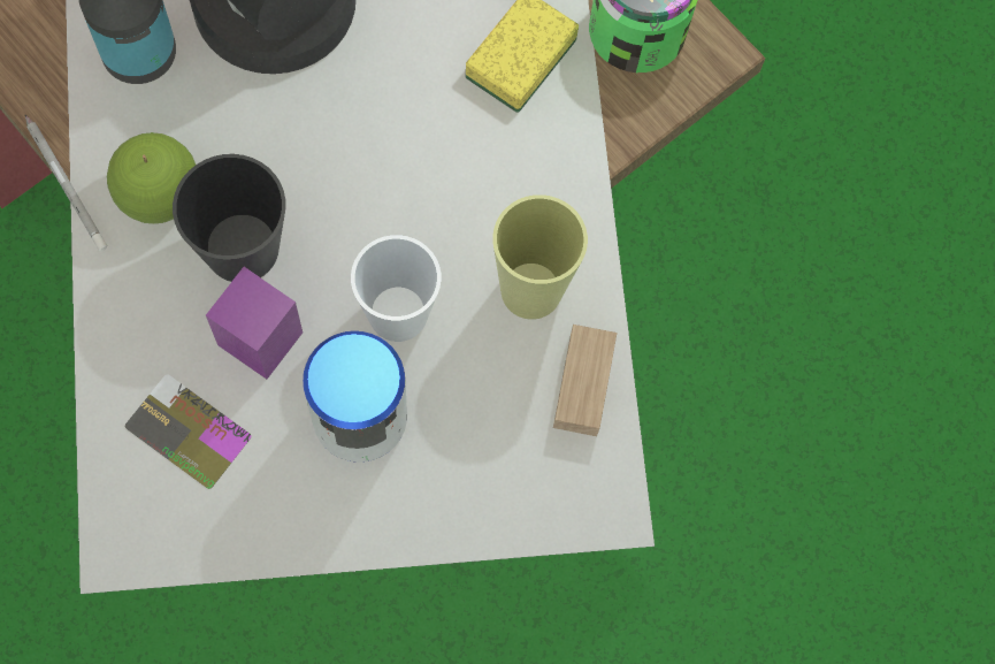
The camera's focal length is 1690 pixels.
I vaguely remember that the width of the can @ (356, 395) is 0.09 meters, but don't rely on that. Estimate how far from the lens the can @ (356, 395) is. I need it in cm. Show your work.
Real span ≈ 7.1 cm
Edge pixels: (307, 402), (405, 390)
Apparent span = √((405 − 307)² + (402 − 390)²) = 99 px
Distance from the camera = focal length × real span / apparent span = 1690 × 7.1 / 99 = 121.2 cm
